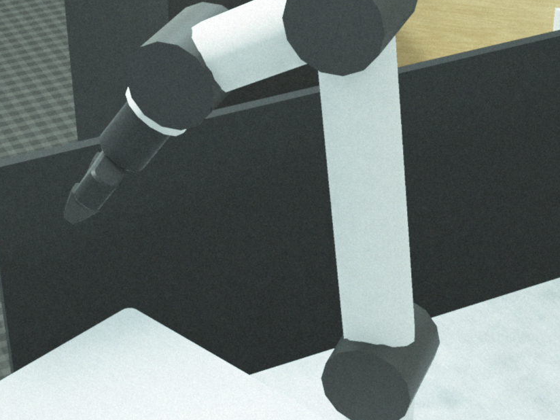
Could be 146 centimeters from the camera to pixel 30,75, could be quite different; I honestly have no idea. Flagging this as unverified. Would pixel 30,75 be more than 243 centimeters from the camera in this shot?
Yes
